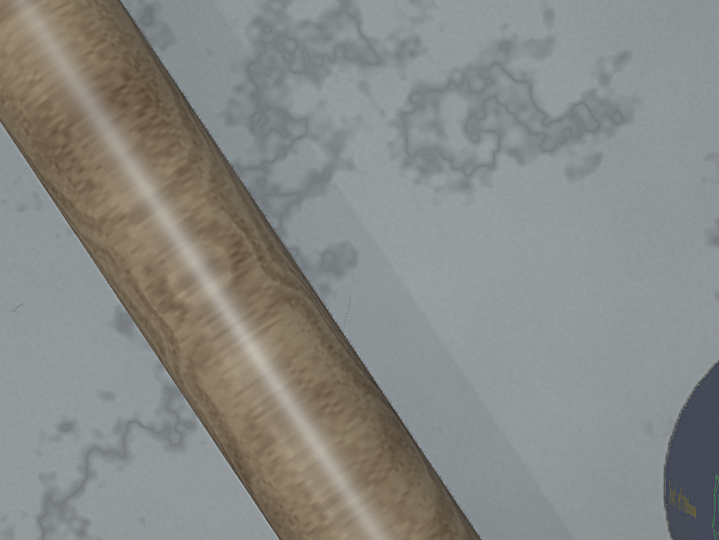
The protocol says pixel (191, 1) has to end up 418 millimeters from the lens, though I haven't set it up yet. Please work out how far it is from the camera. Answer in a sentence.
In camera coordinates, pixel (191, 1) has a depth of 350 millimeters.

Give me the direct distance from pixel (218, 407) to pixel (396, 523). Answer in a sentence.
In the real scene, pixel (218, 407) and pixel (396, 523) are separated by 31 millimeters, point to point.

